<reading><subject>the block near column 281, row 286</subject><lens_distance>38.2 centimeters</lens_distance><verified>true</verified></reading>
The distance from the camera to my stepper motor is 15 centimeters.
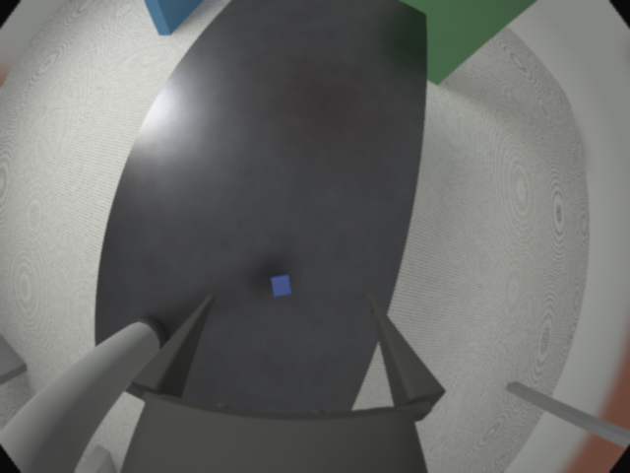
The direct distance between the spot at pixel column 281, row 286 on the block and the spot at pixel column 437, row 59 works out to 161.1 centimeters.
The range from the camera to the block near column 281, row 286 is 38.2 centimeters.
